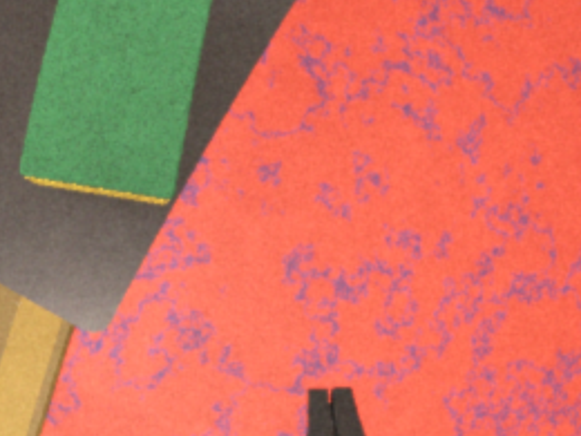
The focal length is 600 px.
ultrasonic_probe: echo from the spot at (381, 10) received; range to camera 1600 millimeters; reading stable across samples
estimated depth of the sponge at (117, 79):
333 millimeters
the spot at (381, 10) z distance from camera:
1600 millimeters
